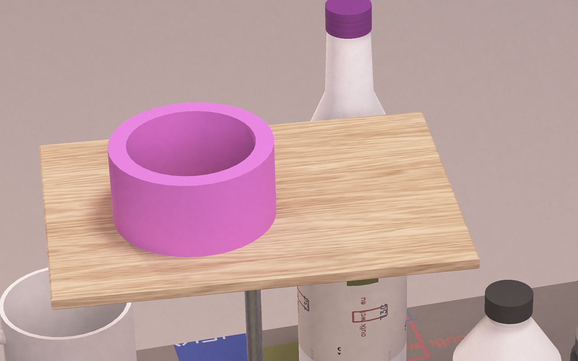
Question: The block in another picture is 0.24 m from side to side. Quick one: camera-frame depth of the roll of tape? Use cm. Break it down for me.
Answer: Actual size ≈ 9.6 cm
Opposite edges: (110, 183), (275, 176)
Size in the image = √((275 − 110)² + (183 − 176)²) = 165 px
Focal length ≈ 2180 px
Depth = focal length × actual size ÷ size in the image = 2180 × 9.6 ÷ 165 = 126.8 cm
